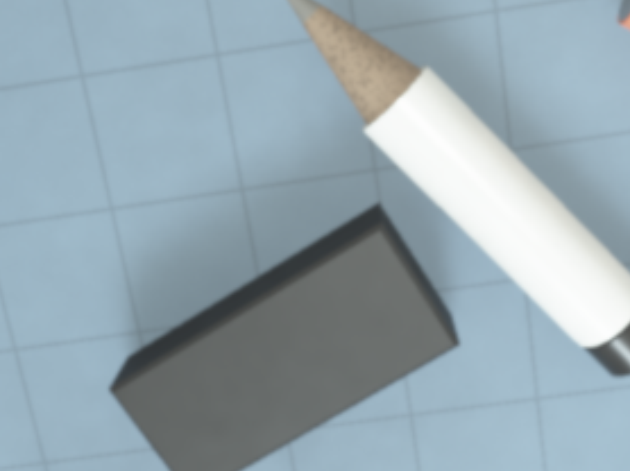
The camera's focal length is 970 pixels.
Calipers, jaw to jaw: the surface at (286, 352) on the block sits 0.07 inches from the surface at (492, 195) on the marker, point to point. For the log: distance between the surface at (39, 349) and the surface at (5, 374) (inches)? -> ~0.4 inches
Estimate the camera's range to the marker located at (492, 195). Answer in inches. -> ~7.5 inches
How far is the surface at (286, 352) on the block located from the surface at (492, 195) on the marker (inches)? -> About 2.1 inches, going by the photo. Is 0.07 inches a typo?
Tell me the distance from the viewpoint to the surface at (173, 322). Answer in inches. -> ~8.7 inches
